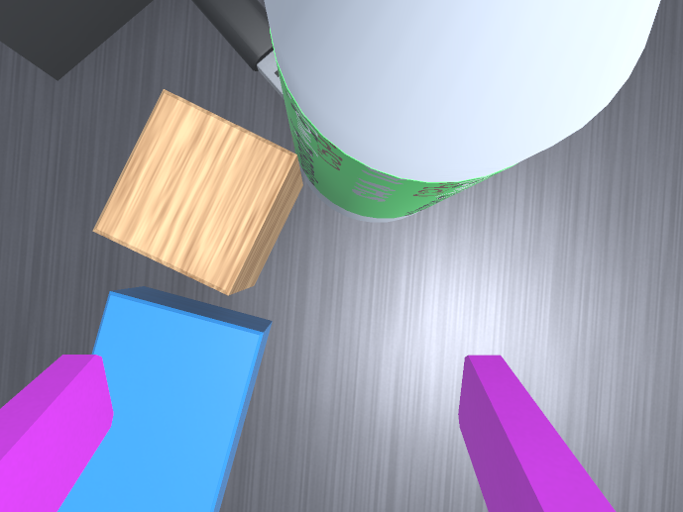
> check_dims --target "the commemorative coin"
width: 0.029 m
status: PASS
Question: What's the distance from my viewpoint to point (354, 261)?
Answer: Roughly 0.148 m from the viewpoint.

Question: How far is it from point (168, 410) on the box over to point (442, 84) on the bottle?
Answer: roughly 0.106 m

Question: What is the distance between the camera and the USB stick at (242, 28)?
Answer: Estimated at 0.138 m.

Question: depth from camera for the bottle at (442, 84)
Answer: Roughly 0.05 m from the viewpoint.

